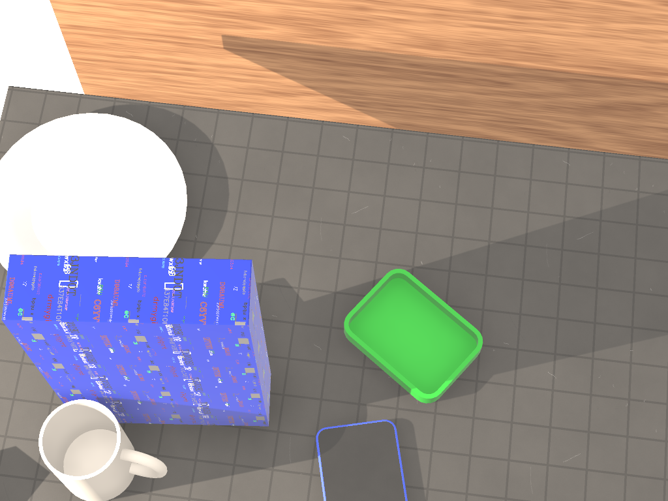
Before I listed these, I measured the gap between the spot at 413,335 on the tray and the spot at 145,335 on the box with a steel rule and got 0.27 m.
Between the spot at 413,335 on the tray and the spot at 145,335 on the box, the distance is 0.27 m.
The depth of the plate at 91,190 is 1.007 m.
